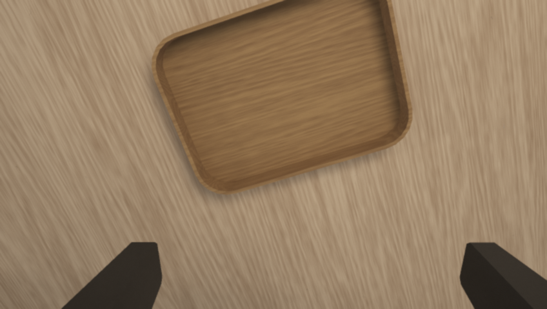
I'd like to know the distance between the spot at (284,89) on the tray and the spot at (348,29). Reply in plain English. About 5.8 cm.
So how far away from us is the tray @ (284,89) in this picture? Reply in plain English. 26.3 cm, roughly.
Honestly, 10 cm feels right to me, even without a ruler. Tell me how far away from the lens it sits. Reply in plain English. It's about 26.3 cm away.
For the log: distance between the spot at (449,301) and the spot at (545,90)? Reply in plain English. My estimate is 19.4 cm.
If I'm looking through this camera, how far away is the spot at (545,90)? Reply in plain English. That's 26.9 cm.
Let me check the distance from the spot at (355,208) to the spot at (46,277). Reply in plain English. That's roughly 26.8 cm.
